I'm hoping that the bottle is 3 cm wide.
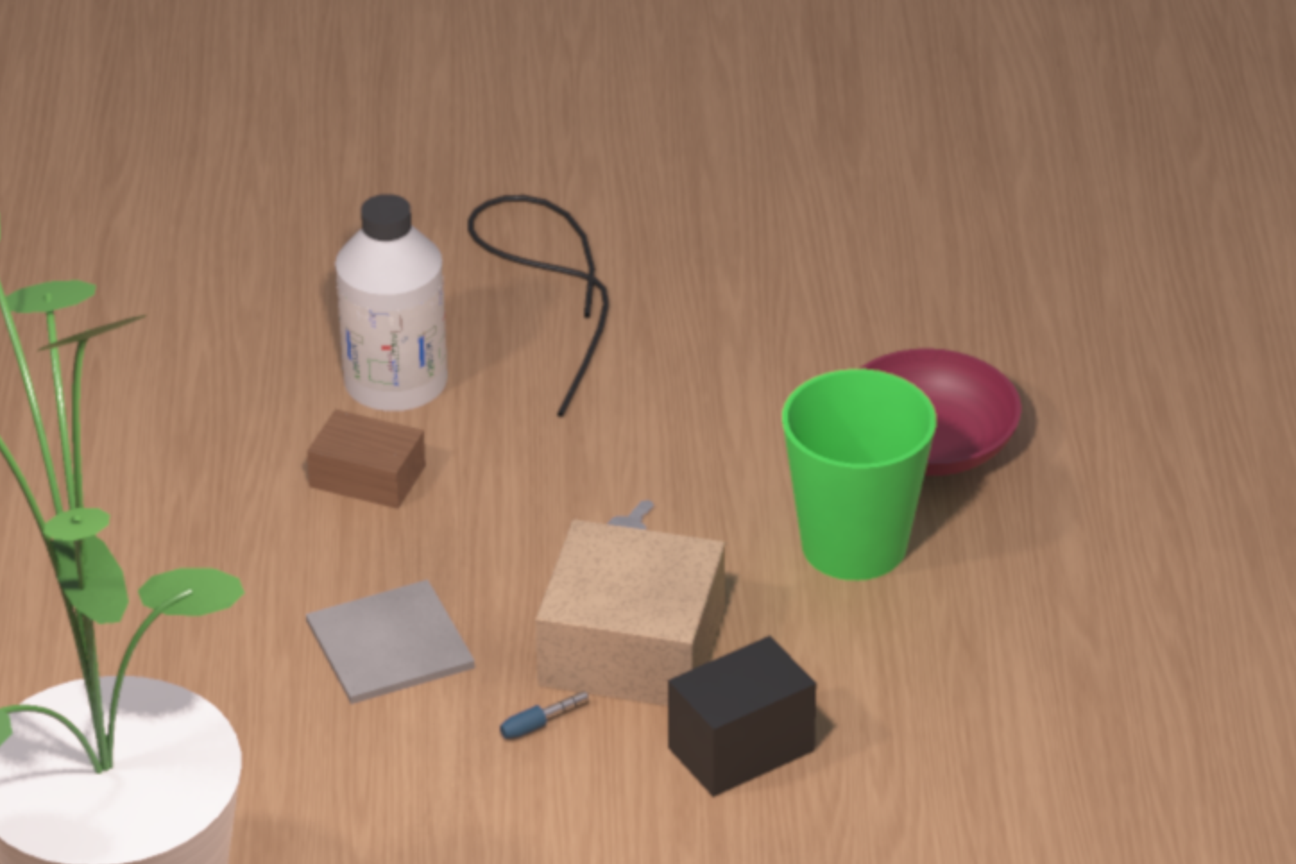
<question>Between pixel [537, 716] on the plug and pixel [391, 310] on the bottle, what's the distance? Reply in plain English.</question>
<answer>Roughly 30 cm.</answer>
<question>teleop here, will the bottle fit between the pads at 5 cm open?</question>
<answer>No.</answer>
